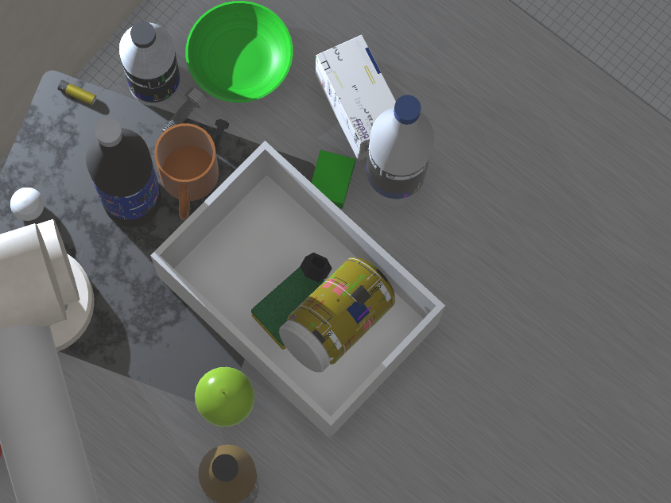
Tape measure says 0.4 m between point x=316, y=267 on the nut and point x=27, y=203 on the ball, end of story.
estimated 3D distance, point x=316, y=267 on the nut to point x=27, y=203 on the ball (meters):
0.4
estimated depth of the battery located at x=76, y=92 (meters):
2.5
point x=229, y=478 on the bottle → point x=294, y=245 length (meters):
0.4
